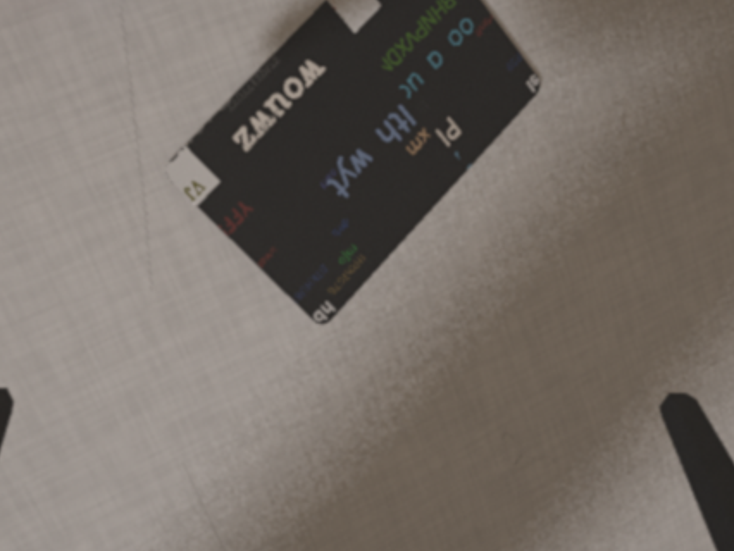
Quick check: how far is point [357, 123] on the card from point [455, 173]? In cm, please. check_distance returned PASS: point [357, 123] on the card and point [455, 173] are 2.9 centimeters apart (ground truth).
2.9 centimeters
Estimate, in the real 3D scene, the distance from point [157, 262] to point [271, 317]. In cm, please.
~3 centimeters
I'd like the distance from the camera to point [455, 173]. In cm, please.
~18.1 centimeters
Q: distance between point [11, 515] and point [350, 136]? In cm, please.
~11.7 centimeters
